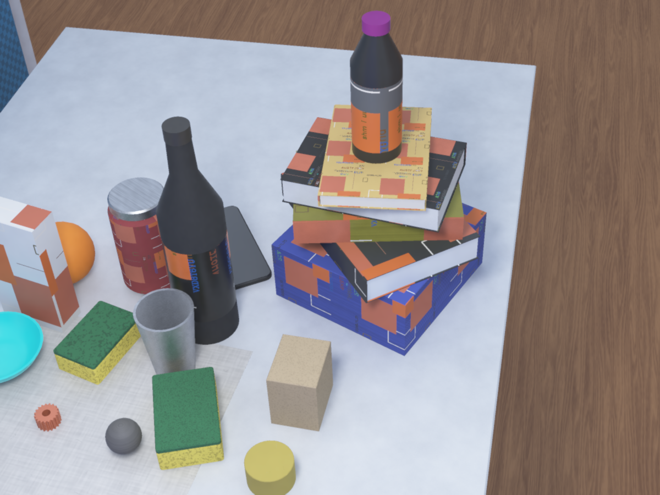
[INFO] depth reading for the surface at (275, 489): 107 cm.
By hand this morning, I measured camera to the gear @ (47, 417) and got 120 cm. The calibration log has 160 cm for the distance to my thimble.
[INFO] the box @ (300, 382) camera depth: 114 cm.
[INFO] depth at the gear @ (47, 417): 120 cm.
